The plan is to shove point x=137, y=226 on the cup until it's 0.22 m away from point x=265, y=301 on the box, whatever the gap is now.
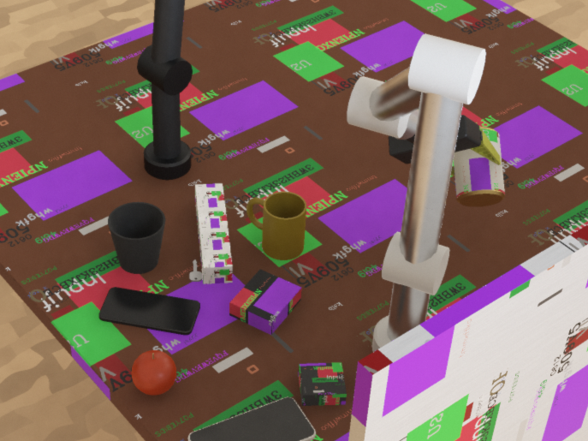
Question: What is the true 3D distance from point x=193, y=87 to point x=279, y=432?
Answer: 0.83 m

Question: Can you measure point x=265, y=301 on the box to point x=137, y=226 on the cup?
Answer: 0.25 m

